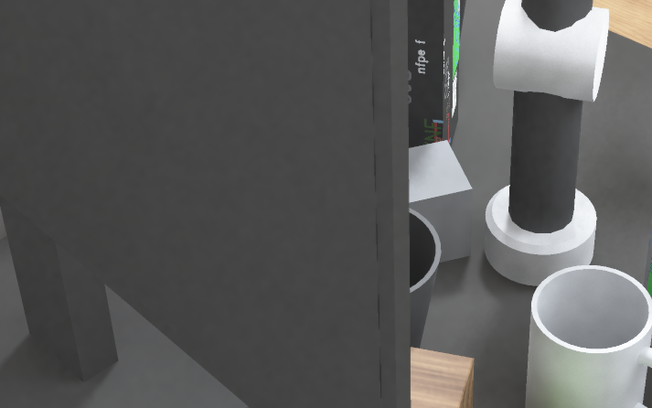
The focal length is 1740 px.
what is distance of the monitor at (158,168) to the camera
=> 76.7 cm
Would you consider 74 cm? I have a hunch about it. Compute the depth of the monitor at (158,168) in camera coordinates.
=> 76.7 cm
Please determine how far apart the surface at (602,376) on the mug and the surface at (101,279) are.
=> 27.2 cm
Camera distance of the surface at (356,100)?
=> 61.3 cm
